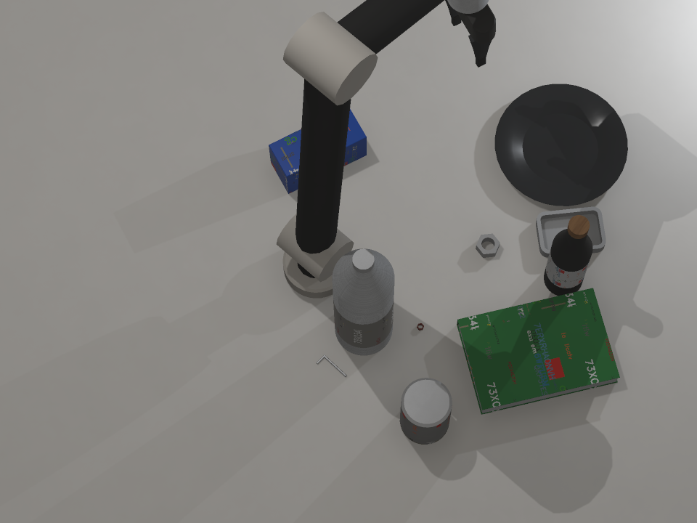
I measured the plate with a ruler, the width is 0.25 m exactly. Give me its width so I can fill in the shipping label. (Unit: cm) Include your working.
Real size = 25.0 cm (given)
So the width is 25.0 cm.
